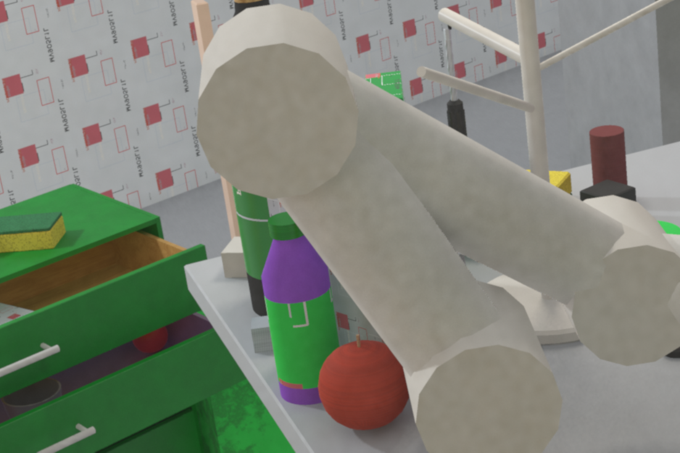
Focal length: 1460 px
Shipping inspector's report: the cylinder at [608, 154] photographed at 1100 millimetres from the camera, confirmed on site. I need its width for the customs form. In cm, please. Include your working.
Depth ≈ 110.0 cm (your figure)
Endpoints: (591, 156), (625, 154)
Apparent size = √((625 - 591)² + (156 - 154)²) = 34 px
Actual size = depth · apparent size / focal length = 110.0 · 34 / 1460 = 2.6 cm
